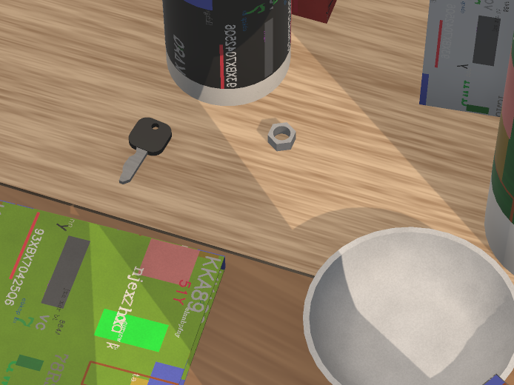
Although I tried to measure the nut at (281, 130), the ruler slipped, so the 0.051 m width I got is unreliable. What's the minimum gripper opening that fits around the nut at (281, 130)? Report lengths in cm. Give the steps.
Distance from the camera ≈ 105.7 cm
Opposite edges: (267, 136), (295, 136)
Apparent span = 295 - 267 = 28 px
Focal length ≈ 2060 px
Physical span = distance from the camera · apparent span / focal length = 105.7 · 28 / 2060 = 1.4 cm
